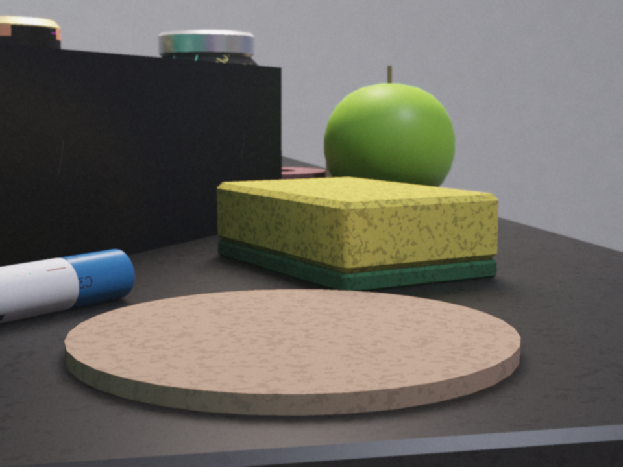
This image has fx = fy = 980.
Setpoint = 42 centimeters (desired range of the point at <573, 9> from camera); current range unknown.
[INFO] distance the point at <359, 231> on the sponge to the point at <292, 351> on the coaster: 9.1 centimeters.
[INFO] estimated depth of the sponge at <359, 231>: 29.3 centimeters.
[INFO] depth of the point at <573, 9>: 397.6 centimeters.
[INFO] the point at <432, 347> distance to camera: 21.1 centimeters.
